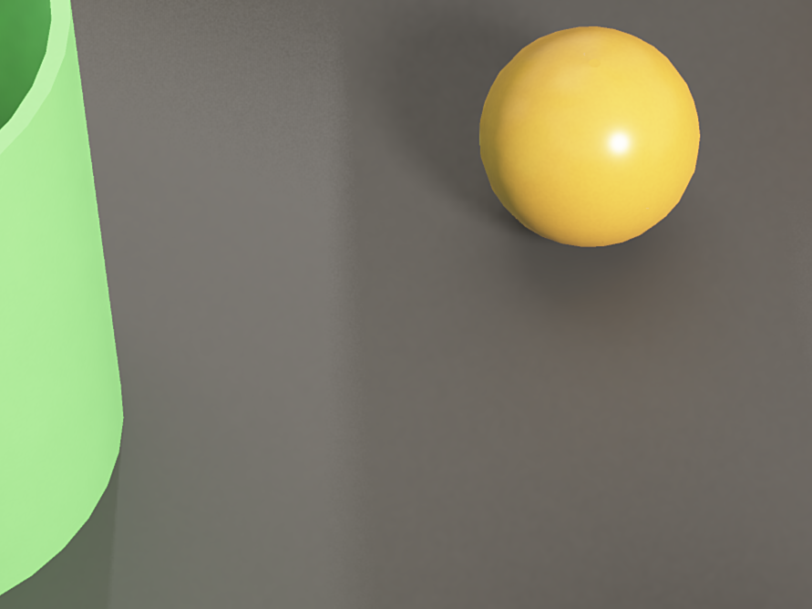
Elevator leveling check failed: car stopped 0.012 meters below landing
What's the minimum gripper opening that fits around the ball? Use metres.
0.042 meters.

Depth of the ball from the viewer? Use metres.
0.55 meters.

